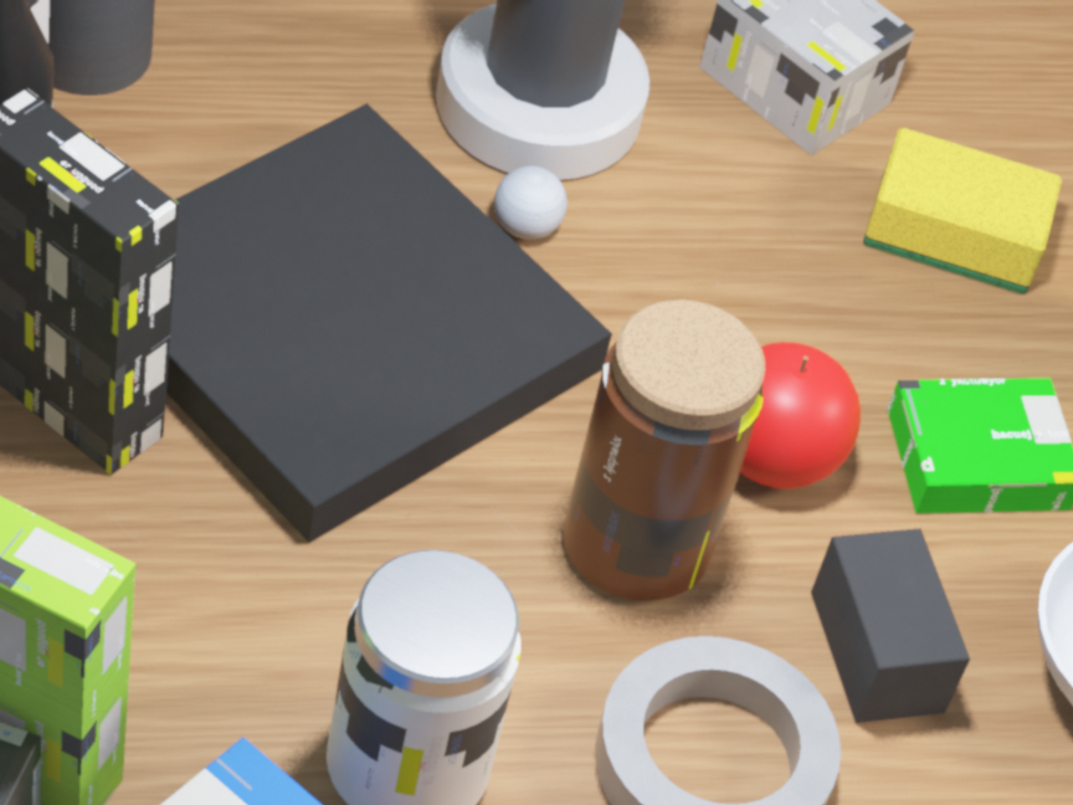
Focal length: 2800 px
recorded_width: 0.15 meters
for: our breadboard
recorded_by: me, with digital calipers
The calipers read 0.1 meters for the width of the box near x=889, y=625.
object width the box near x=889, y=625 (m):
0.1
